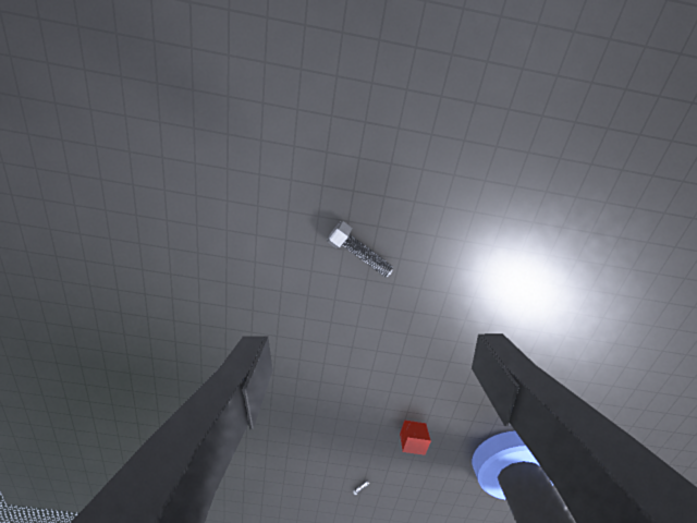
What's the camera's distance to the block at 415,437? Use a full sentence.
The distance from the camera to the block at 415,437 is 291 mm.
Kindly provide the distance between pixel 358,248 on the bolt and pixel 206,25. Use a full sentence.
In the real scene, pixel 358,248 on the bolt and pixel 206,25 are separated by 181 mm, point to point.
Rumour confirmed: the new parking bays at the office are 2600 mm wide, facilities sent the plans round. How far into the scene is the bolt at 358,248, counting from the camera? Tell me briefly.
The bolt at 358,248 sits 223 mm from the camera.
